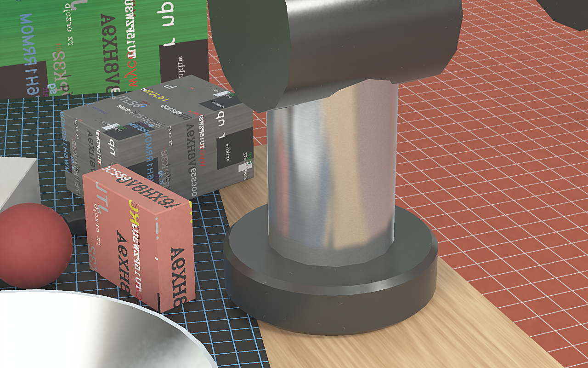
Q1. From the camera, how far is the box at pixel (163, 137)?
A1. about 95.2 centimeters

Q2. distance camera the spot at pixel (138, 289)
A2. about 84.6 centimeters

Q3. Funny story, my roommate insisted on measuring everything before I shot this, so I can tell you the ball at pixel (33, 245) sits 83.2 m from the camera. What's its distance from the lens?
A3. About 83.2 centimeters, going by the photo. Is 83.2 m a typo?

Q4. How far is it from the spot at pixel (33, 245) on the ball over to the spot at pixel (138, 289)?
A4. about 7.3 centimeters

